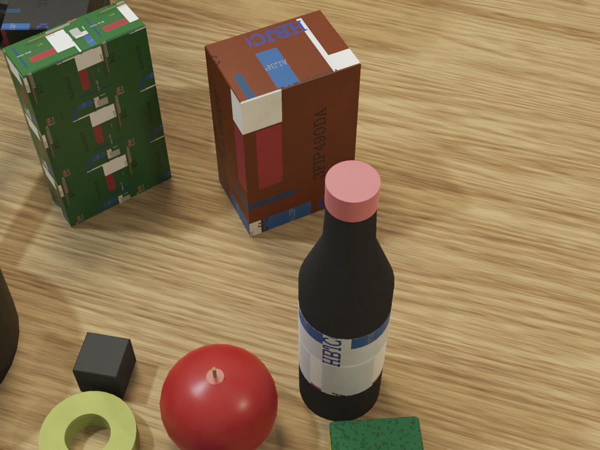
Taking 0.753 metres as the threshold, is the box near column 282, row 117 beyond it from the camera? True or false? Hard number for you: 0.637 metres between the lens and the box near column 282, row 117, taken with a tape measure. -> False
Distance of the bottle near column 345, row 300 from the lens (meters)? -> 0.517 metres
